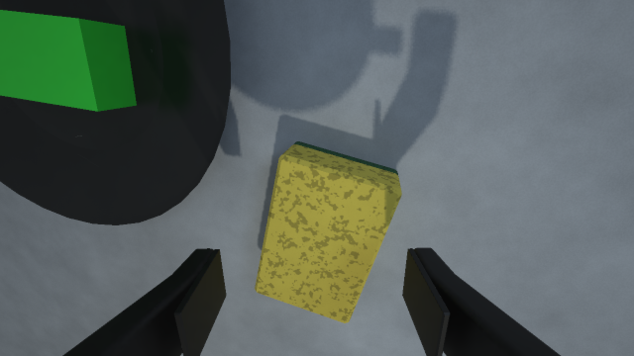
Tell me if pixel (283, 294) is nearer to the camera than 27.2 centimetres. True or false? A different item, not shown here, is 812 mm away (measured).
true
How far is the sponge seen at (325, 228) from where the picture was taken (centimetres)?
14.8 centimetres
